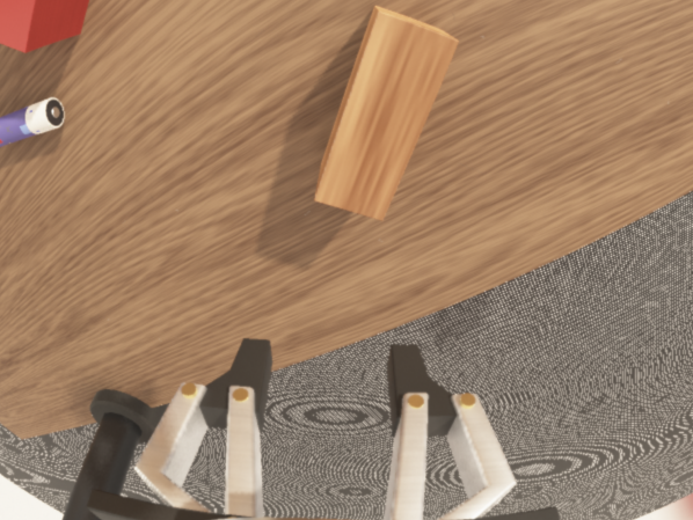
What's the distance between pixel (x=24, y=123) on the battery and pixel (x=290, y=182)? 188 mm
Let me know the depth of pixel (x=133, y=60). 217 mm
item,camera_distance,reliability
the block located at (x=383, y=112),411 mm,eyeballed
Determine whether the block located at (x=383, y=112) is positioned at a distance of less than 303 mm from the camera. yes
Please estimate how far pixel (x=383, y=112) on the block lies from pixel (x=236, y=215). 135 mm
